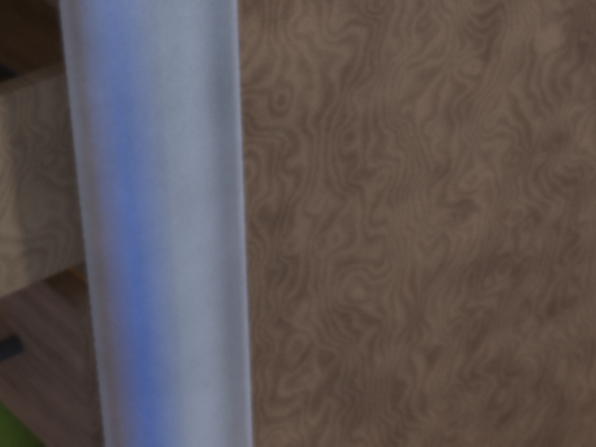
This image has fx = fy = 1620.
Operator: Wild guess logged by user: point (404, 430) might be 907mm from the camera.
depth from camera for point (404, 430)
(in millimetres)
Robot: 703mm.
